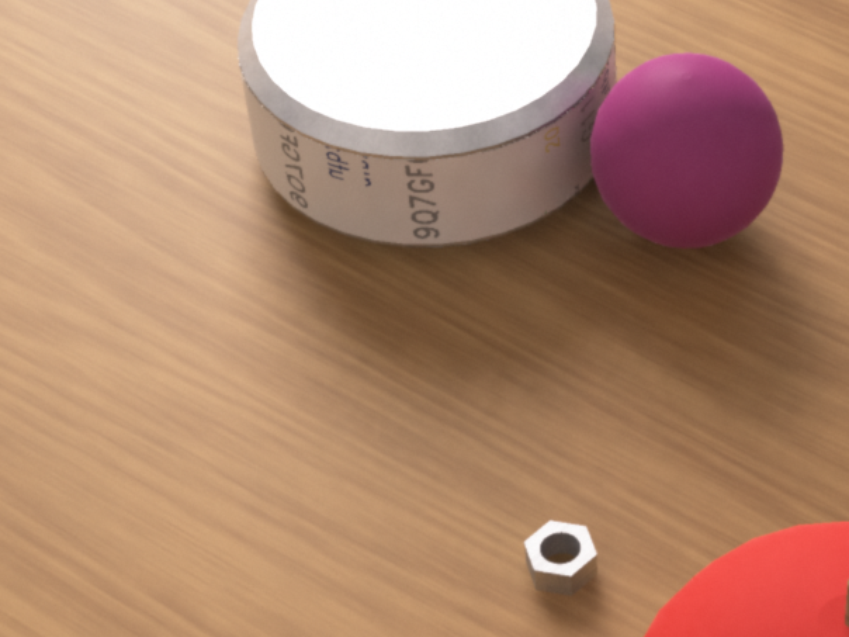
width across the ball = 4.1 centimetres
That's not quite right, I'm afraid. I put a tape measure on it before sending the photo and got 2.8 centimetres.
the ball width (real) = 2.8 centimetres
